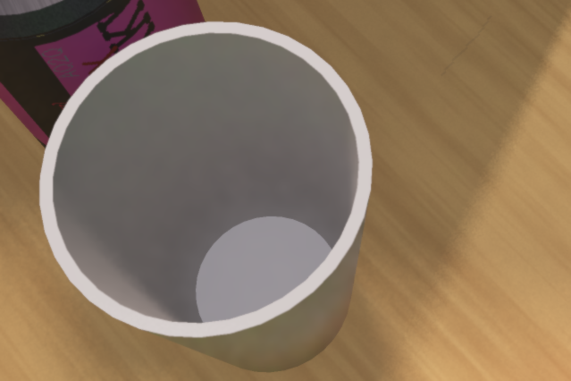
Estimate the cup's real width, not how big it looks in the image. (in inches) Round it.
3 in
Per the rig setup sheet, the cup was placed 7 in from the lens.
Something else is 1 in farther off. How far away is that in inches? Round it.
8 in
